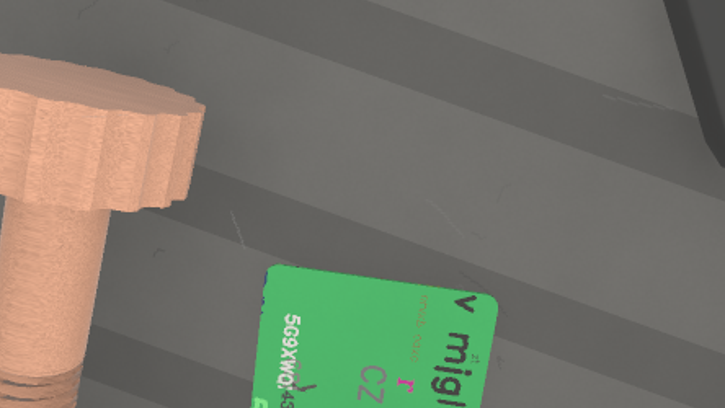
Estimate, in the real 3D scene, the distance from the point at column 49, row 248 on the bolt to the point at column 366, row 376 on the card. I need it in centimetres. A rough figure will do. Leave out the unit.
8
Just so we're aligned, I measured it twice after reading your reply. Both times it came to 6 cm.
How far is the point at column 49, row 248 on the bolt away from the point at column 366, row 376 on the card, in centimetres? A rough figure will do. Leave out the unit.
6
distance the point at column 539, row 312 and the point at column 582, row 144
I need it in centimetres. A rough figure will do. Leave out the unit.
3
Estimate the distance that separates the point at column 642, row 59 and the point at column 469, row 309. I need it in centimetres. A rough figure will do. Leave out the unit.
5
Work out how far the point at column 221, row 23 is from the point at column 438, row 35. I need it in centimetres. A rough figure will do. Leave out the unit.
4
